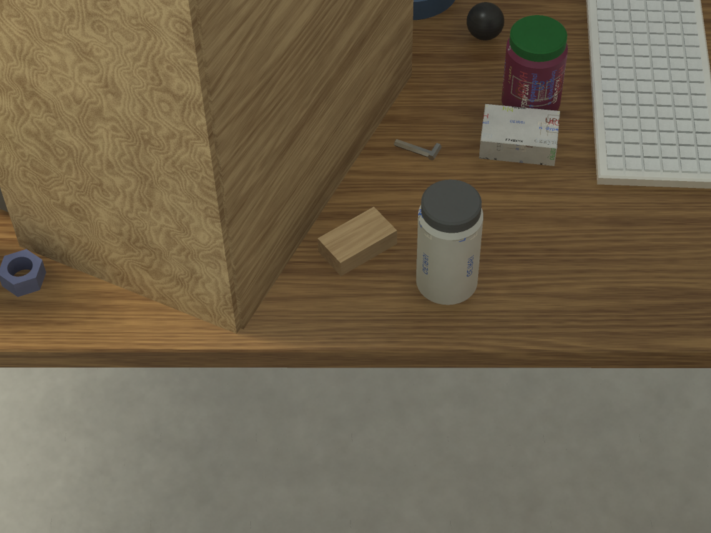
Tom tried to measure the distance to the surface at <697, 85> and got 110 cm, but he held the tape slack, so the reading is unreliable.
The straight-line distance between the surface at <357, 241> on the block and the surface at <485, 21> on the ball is 33.5 cm.
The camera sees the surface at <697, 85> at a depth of 148.5 cm.
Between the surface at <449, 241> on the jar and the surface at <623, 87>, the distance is 36 cm.
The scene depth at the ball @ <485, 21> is 152.7 cm.
